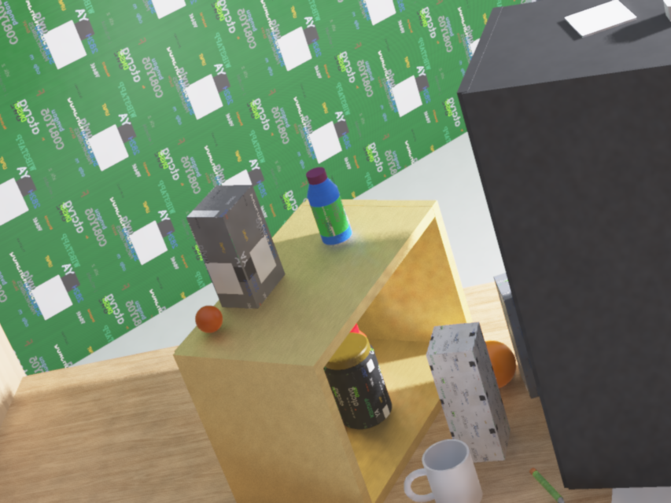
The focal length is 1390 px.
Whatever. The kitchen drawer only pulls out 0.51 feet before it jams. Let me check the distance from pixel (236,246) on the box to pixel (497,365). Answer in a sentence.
I'd say 1.5 feet.
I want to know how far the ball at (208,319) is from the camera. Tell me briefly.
Estimated at 6.5 feet.
